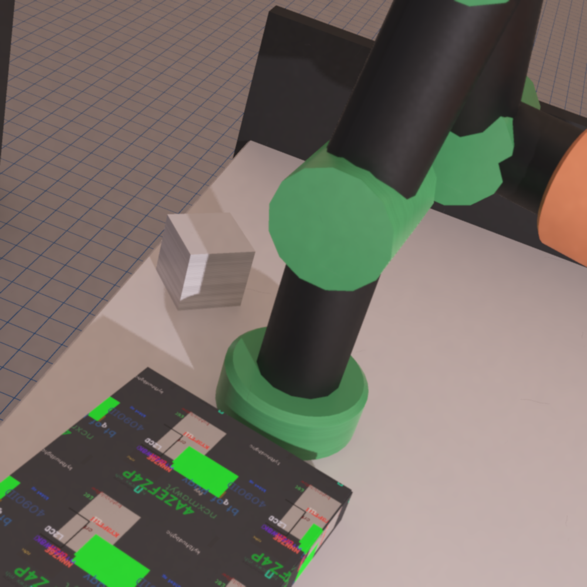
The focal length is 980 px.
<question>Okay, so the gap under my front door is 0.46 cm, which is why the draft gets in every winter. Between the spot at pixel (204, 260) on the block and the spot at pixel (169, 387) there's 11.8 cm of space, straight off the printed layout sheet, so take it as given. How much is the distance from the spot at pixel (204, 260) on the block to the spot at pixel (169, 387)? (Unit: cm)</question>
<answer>11.8</answer>
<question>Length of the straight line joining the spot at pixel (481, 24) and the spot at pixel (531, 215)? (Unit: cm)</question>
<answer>46.4</answer>
